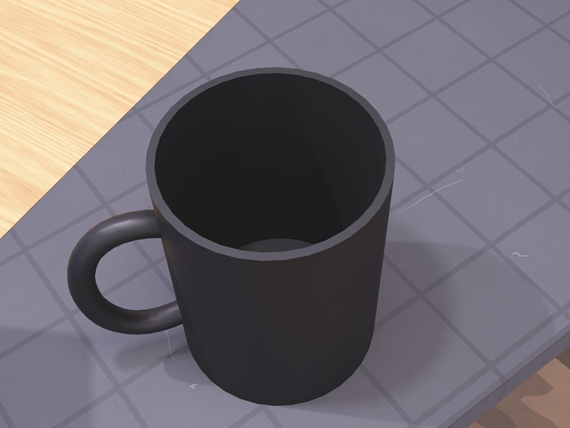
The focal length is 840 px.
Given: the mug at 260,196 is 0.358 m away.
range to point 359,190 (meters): 0.325
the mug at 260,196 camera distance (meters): 0.358
